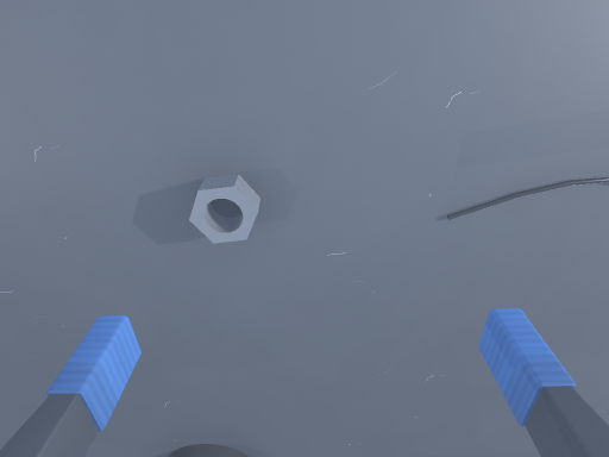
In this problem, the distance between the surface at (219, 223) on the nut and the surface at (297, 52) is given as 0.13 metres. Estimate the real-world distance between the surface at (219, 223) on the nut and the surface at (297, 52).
0.13 metres

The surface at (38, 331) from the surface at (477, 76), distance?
0.424 metres

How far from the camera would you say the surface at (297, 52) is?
0.223 metres

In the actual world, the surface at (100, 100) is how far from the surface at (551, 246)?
0.362 metres

